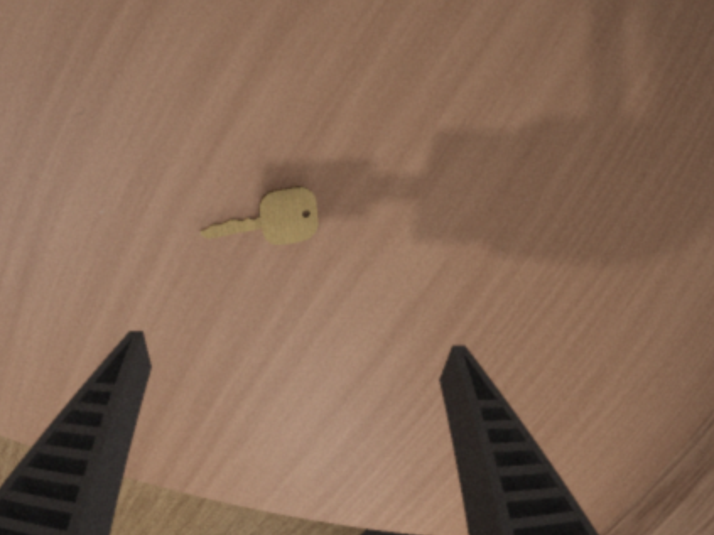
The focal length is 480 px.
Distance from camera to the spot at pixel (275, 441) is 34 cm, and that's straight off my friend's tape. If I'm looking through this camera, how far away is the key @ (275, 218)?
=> about 26.3 cm
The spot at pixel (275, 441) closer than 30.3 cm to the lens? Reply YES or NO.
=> NO
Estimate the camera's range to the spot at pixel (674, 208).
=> about 38.1 cm
